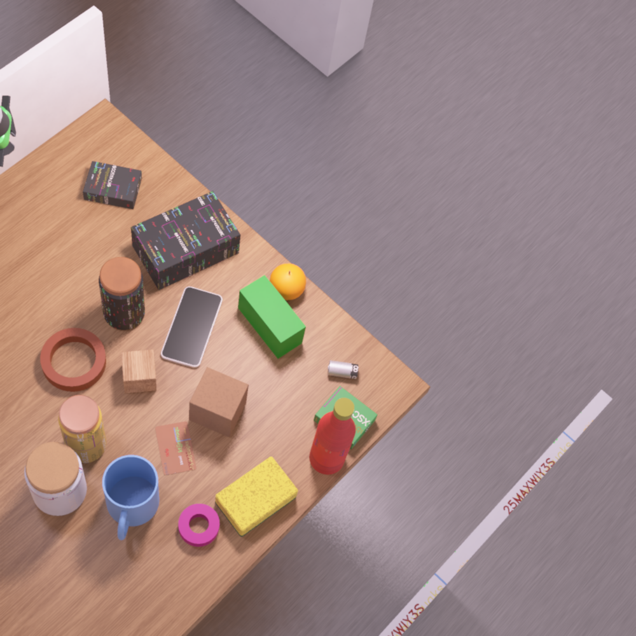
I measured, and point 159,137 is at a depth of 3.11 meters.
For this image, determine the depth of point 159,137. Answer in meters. 3.11 meters.
